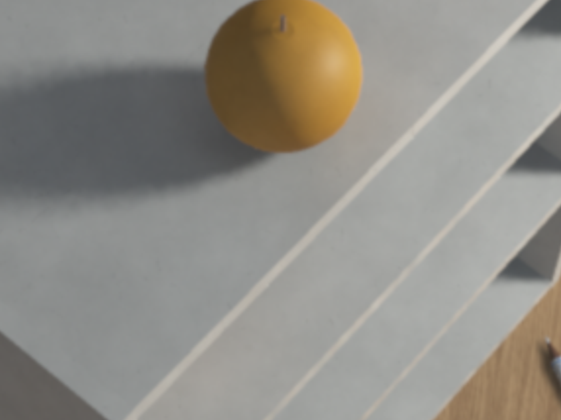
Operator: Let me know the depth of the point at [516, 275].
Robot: roughly 1391 mm
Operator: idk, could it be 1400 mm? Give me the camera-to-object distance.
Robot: roughly 1391 mm
